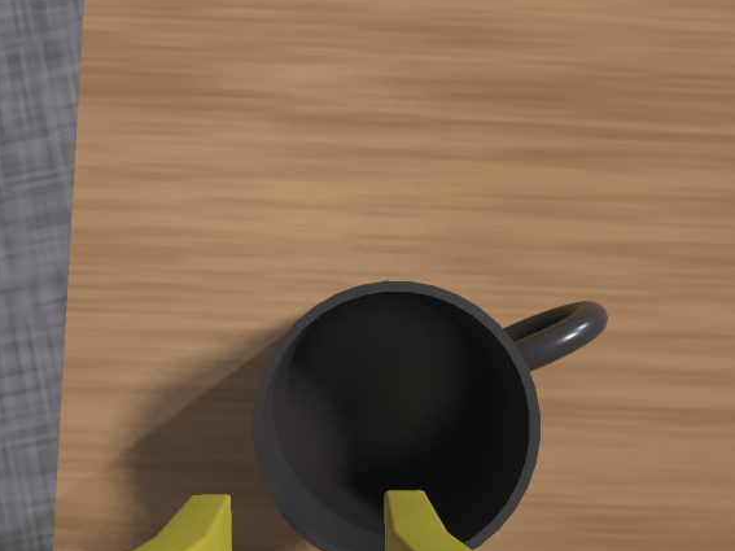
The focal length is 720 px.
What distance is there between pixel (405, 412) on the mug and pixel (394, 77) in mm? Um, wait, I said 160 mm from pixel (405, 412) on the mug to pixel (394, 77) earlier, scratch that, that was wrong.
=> About 132 mm
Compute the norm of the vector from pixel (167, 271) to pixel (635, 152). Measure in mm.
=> About 191 mm
